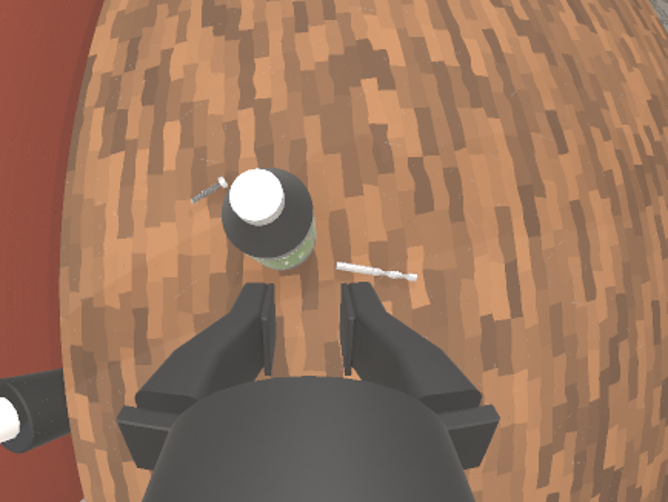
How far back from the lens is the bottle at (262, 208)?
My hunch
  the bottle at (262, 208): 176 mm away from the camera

The bottle at (262, 208) sits about 200 mm away.

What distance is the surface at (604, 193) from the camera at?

It's about 347 mm away.

